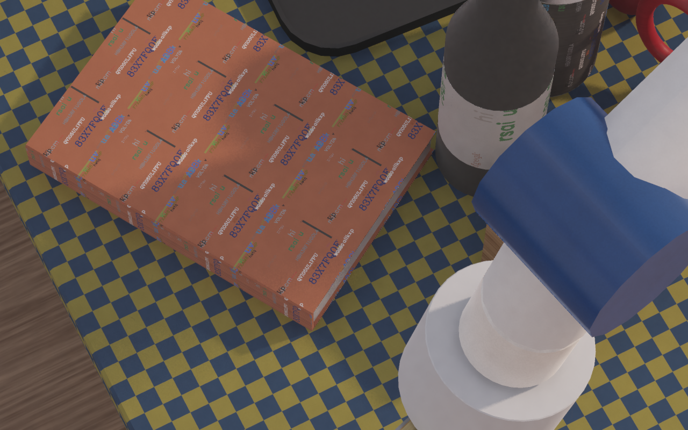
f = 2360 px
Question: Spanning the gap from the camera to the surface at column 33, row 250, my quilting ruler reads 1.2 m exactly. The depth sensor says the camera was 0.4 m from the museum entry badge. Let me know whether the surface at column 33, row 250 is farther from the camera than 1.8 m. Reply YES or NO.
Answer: NO.

